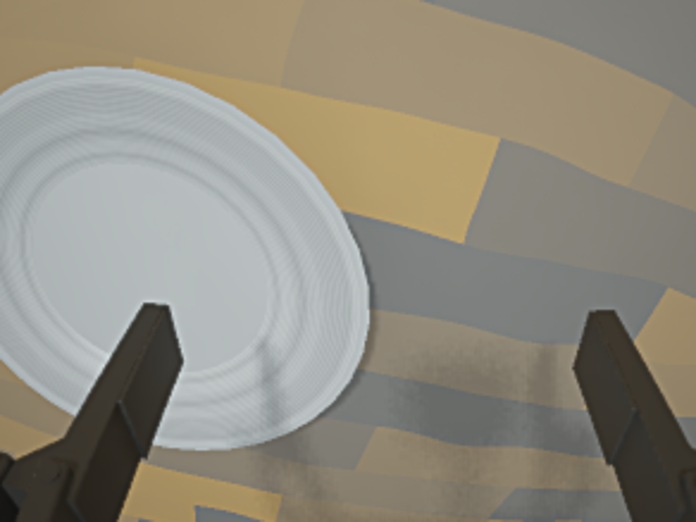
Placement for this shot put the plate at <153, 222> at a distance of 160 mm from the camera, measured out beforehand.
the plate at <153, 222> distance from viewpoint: 160 mm
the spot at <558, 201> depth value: 155 mm
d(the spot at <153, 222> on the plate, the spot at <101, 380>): 82 mm
